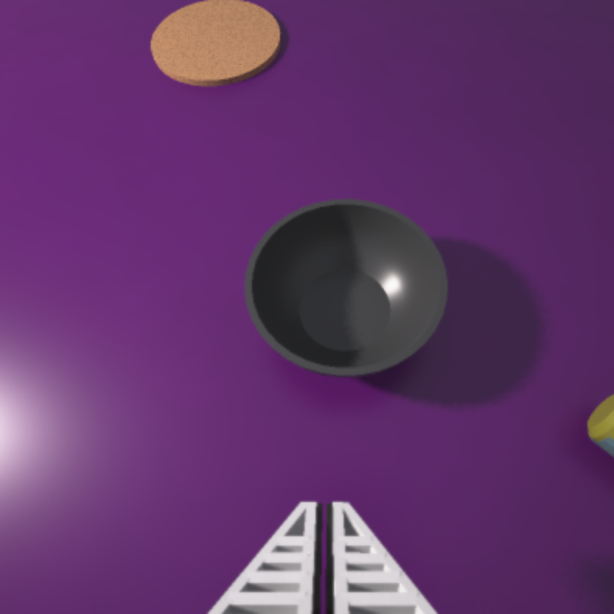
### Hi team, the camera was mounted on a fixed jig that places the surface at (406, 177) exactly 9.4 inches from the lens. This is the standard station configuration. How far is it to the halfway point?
4.7 inches

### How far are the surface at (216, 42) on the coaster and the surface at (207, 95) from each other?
1.9 inches

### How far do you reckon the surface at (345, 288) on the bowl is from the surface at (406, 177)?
3.3 inches

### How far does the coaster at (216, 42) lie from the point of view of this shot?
11.8 inches

